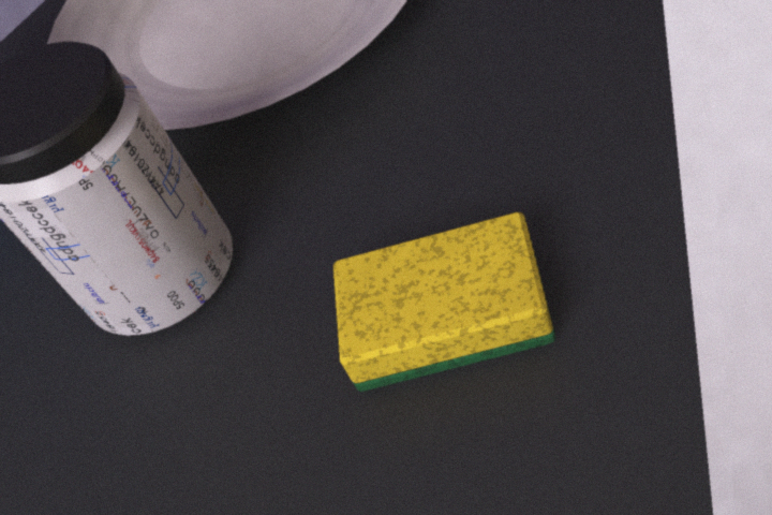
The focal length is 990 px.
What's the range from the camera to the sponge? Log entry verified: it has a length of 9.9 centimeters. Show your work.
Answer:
Real size ≈ 9.9 cm, as given
Edges: (338, 327), (540, 276)
Size in the image = √((540 − 338)² + (327 − 276)²) = 208 px
Depth = focal length × real size / size in the image = 990 × 9.9 / 208 = 47.1 cm
